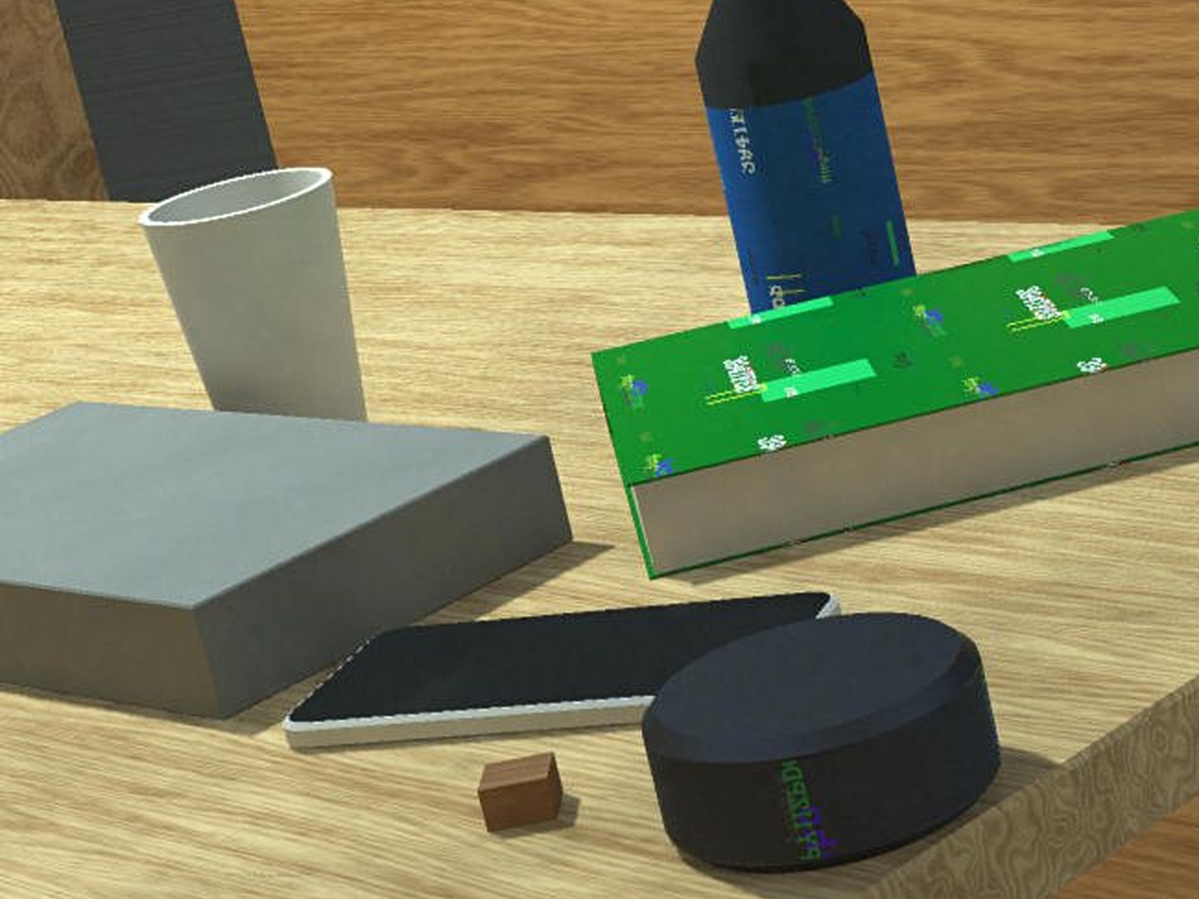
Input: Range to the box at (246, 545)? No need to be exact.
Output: 103 cm
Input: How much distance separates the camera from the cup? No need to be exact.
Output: 120 cm
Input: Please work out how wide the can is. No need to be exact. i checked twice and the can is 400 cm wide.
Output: Roughly 8 cm. The 400 cm figure must have the wrong number or unit.
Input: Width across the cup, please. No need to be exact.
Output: 6 cm
